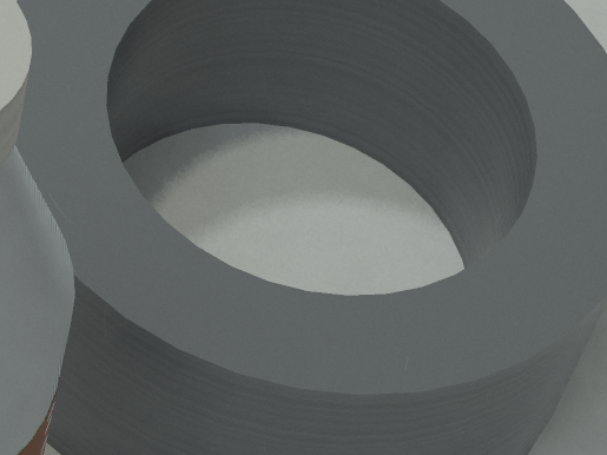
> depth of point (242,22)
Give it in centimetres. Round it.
49
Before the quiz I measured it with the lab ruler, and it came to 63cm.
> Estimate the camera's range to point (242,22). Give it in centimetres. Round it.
63
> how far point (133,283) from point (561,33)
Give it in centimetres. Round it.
13
